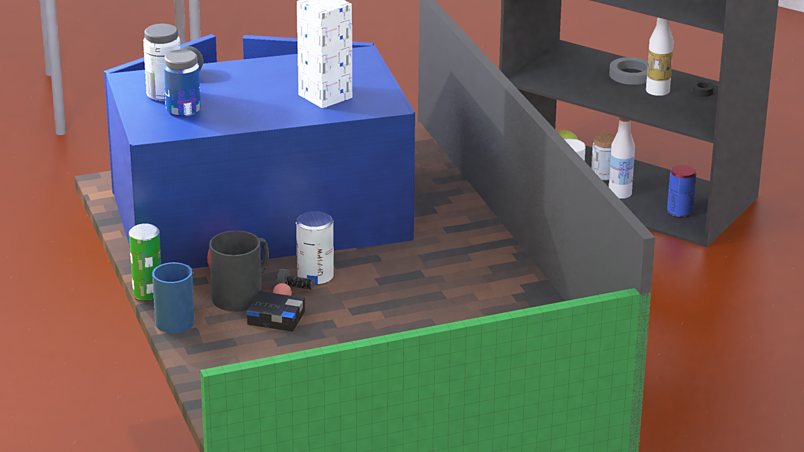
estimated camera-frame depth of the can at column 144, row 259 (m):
3.71
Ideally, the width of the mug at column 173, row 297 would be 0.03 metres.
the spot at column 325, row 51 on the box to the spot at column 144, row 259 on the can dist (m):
0.5
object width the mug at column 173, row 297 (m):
0.07
